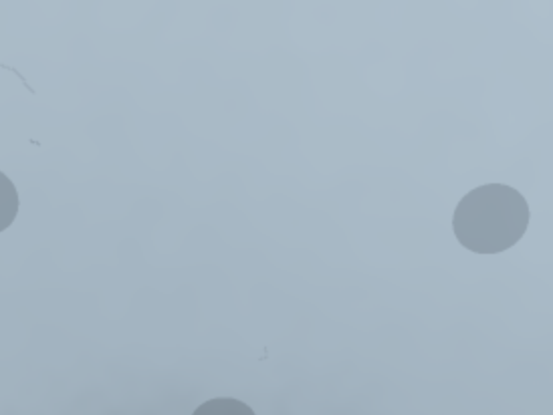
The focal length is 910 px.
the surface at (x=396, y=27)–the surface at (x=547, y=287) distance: 5.2 cm
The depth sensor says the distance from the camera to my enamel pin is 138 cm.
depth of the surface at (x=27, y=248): 14.9 cm
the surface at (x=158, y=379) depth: 15.9 cm
